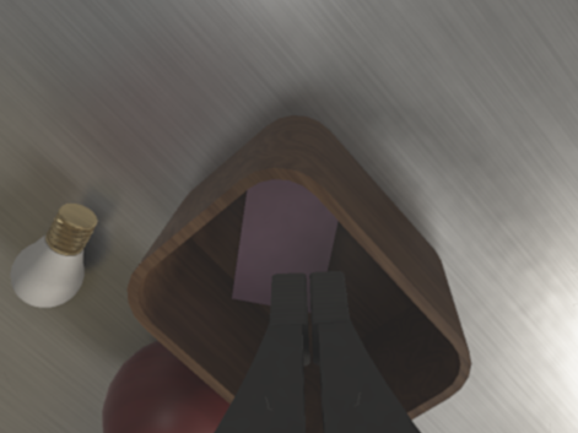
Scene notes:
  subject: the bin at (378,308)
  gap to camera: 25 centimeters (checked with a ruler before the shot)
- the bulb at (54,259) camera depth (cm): 23.1
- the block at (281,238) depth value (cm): 21.8
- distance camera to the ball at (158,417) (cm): 21.8
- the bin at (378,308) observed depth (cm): 25
